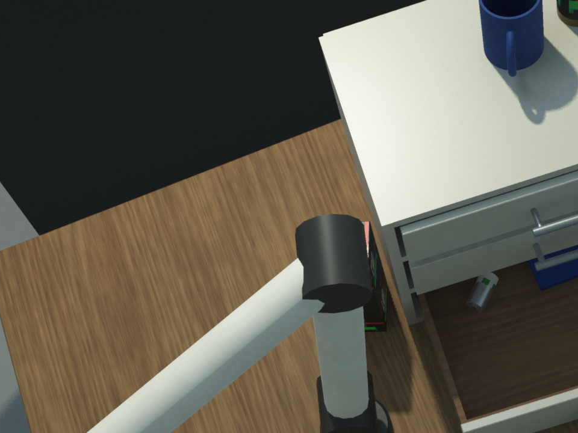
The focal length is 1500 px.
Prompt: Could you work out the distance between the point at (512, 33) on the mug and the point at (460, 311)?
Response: 1.4 ft

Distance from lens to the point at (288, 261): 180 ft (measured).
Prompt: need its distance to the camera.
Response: 180 ft can't be right. It looks like about 7 ft.

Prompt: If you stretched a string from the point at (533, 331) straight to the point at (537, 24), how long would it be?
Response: 1.4 ft

